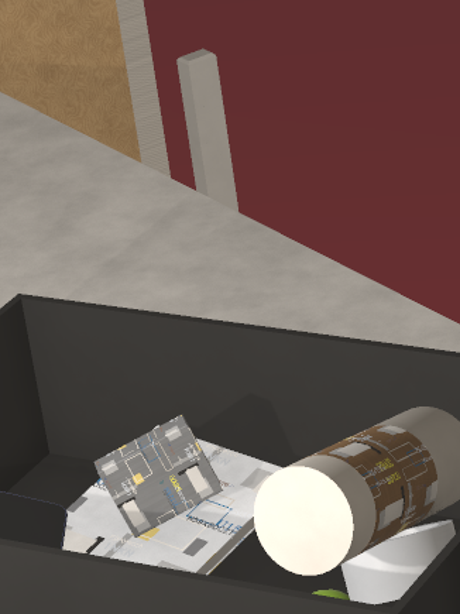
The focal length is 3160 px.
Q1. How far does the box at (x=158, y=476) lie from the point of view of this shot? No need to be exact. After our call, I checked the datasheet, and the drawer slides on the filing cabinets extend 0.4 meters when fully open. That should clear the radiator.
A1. 2.8 meters.

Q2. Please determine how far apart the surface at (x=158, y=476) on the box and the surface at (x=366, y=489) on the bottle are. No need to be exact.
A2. 0.3 meters.

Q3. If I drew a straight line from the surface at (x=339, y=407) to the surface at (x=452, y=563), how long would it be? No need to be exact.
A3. 0.4 meters.

